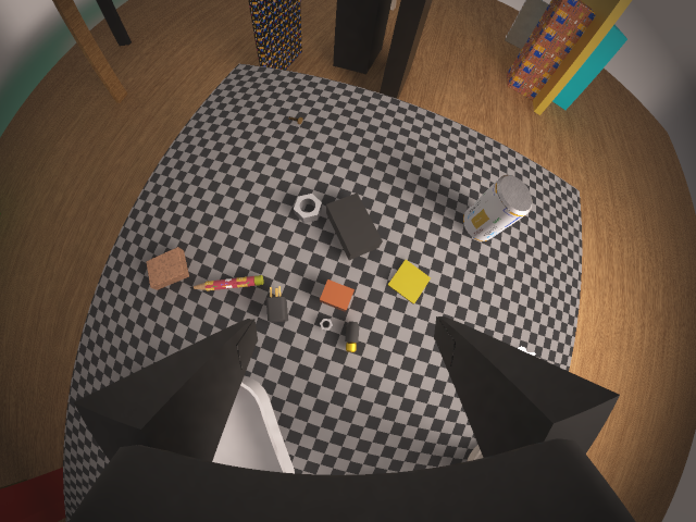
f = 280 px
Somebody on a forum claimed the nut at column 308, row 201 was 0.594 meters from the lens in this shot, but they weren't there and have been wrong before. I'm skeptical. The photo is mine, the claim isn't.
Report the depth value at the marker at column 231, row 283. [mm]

Estimated at 388 millimeters.

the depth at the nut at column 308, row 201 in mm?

I'd say 436 millimeters.

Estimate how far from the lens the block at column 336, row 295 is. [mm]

Estimated at 385 millimeters.

